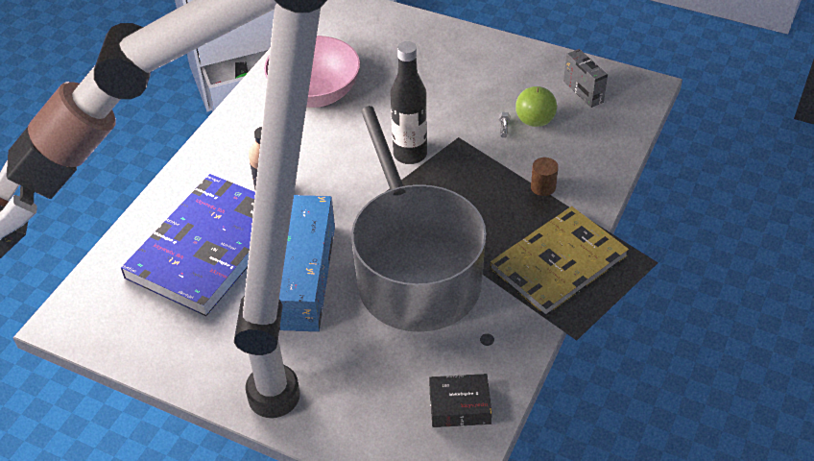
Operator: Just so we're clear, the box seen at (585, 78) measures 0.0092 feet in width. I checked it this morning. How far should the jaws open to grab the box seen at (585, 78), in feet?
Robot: That 0.0092 feet doesn't fit this picture. I'd estimate 0.3 feet.
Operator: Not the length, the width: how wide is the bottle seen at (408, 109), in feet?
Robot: 0.2 feet
